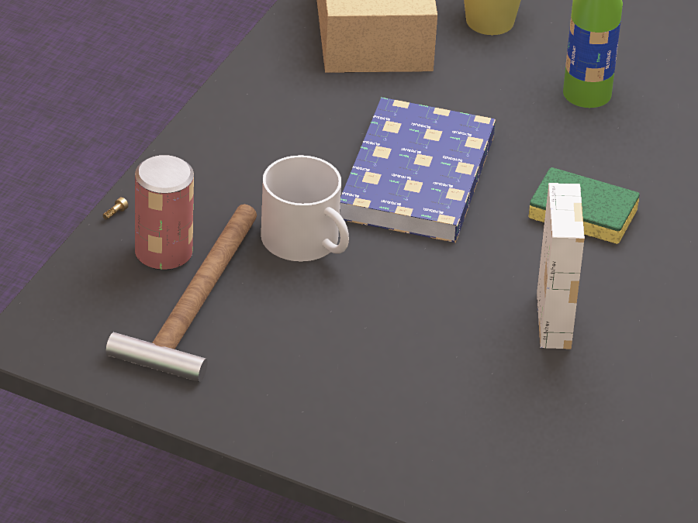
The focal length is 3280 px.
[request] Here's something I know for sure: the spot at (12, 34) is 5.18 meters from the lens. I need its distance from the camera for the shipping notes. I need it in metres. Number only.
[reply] 5.18
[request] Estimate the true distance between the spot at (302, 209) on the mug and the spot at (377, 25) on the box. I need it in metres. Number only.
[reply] 0.37
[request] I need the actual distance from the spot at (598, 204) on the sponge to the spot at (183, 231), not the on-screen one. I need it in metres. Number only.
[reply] 0.49
